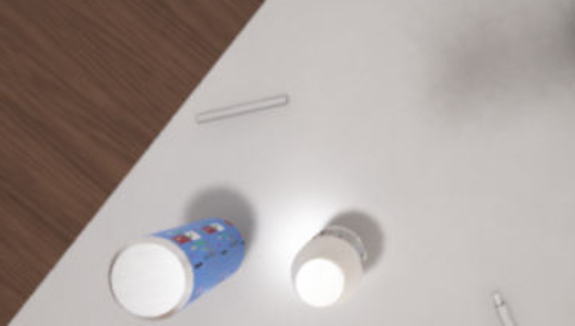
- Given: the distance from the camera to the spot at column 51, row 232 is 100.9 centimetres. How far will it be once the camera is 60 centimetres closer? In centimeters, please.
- 40.9 centimetres
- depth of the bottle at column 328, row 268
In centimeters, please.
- approx. 25.2 centimetres
